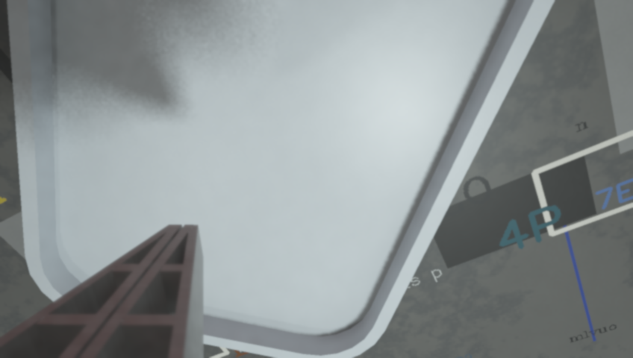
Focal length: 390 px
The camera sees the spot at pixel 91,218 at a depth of 6 inches.
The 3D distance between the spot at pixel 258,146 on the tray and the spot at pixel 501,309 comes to 5 inches.
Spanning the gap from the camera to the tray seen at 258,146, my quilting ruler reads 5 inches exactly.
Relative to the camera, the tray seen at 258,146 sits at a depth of 5 inches.
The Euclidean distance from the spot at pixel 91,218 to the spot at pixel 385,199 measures 4 inches.
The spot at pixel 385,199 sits 5 inches from the camera.
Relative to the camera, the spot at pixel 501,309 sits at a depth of 6 inches.
